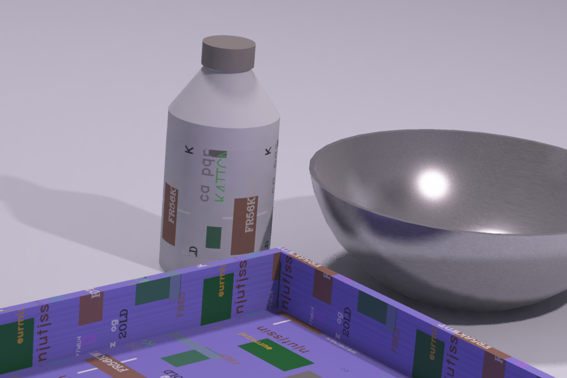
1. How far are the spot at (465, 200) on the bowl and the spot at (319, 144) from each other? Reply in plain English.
Around 20.1 centimetres, point to point.
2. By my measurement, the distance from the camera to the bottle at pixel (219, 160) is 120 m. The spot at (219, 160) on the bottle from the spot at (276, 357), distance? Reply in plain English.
13.3 centimetres or so.
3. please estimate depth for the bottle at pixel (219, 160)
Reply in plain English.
That 120 m doesn't fit this picture. I'd estimate 119.2 centimetres.
